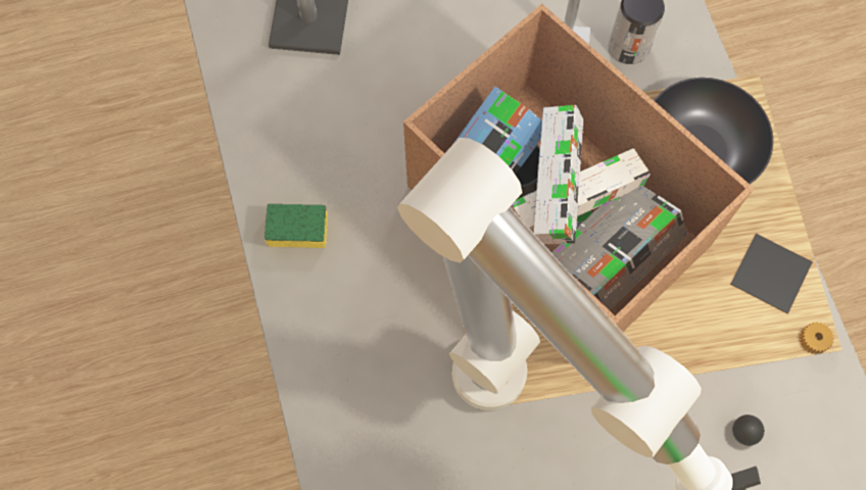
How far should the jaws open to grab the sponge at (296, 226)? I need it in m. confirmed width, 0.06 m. 0.06 m
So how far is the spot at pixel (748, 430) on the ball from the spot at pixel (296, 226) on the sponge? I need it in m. 0.67 m
